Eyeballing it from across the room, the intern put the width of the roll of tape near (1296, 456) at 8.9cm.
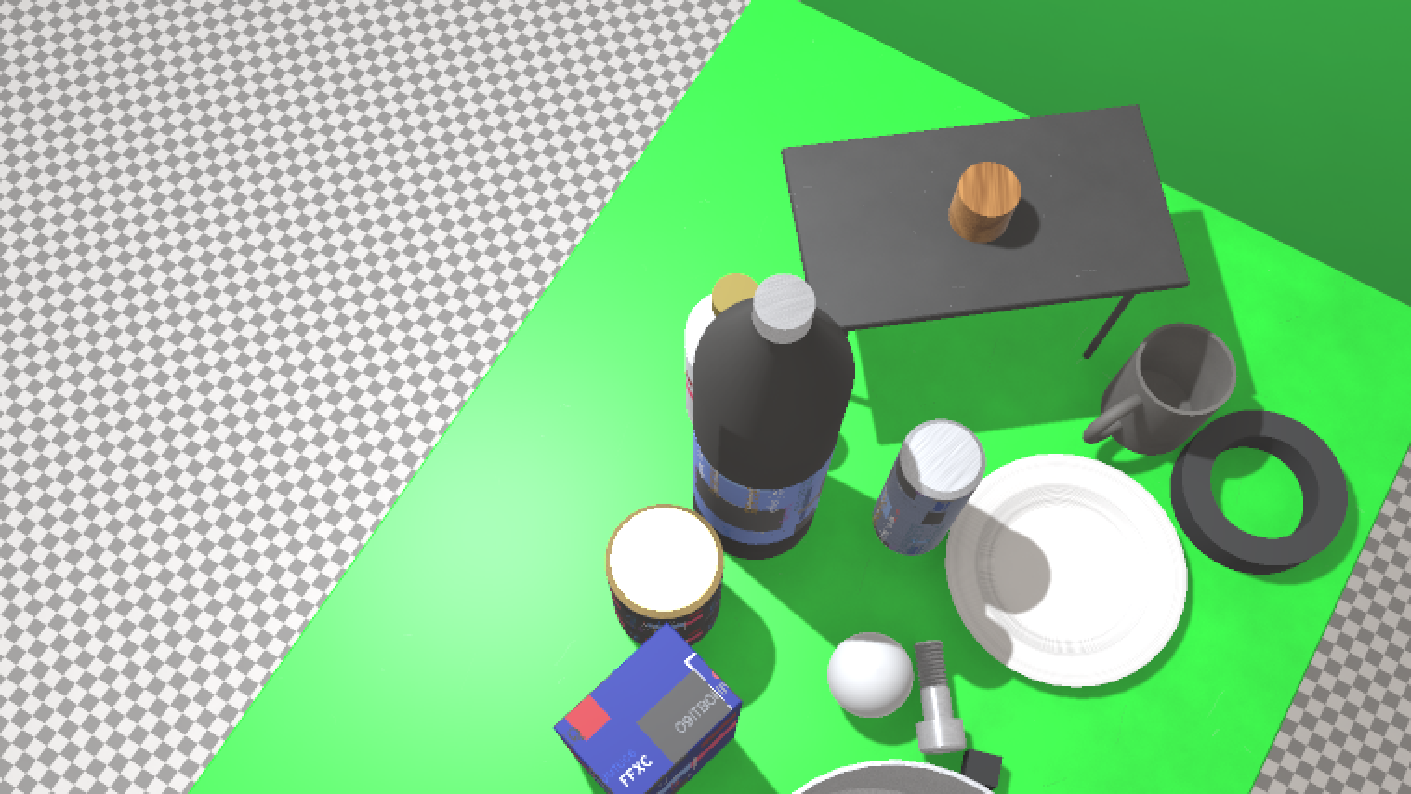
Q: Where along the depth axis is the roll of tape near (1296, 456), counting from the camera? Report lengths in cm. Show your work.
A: Real size ≈ 11.3 cm
Endpoints: (1199, 432), (1317, 551)
Size in the image = sqrt((1317 - 1199)^2 + (551 - 432)^2) = 168 px
Focal length ≈ 1270 px
Depth = focal length * real size / size in the image = 1270 * 11.3 / 168 = 85.4 cm
